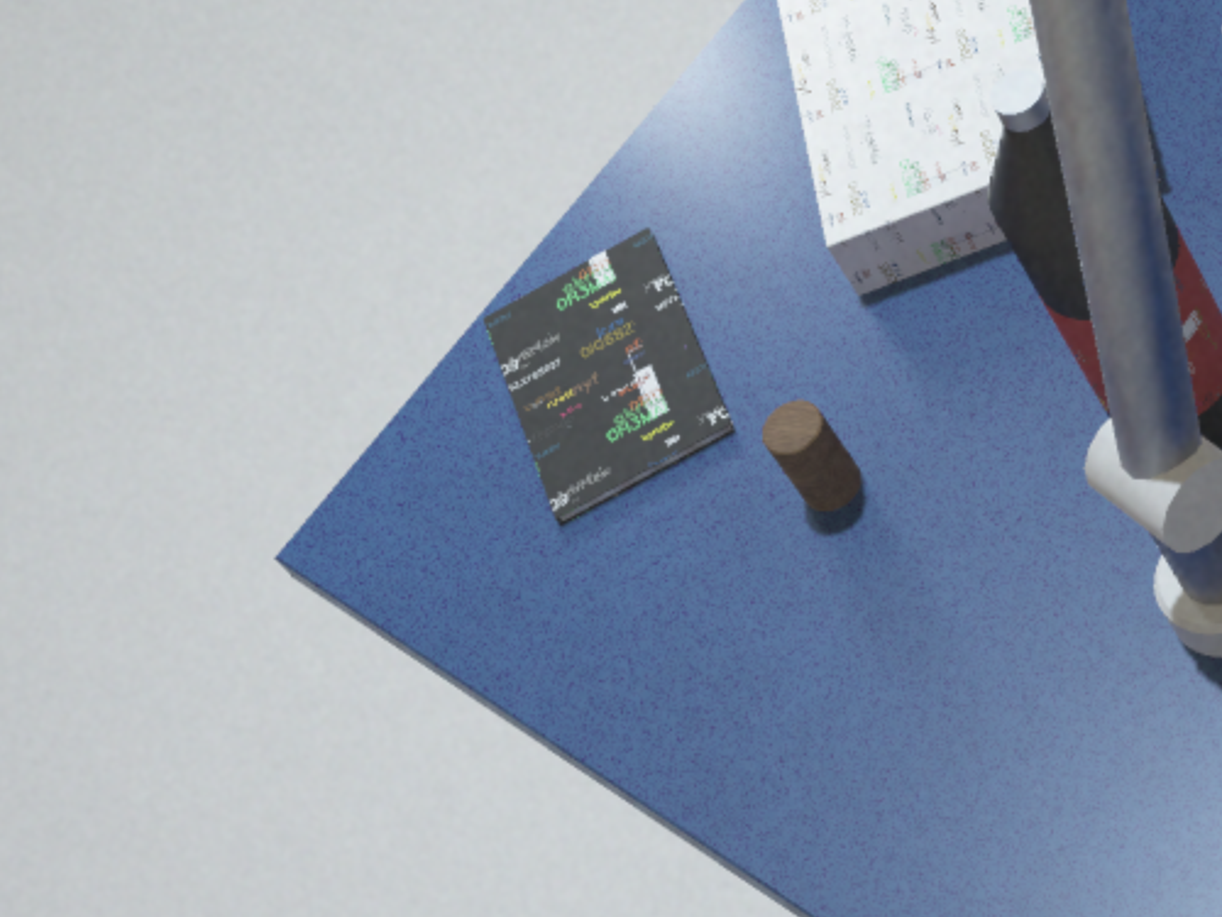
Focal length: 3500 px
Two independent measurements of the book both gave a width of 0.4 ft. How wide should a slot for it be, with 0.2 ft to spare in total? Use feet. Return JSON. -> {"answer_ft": 0.6}
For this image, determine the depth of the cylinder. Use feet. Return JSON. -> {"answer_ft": 6.7}
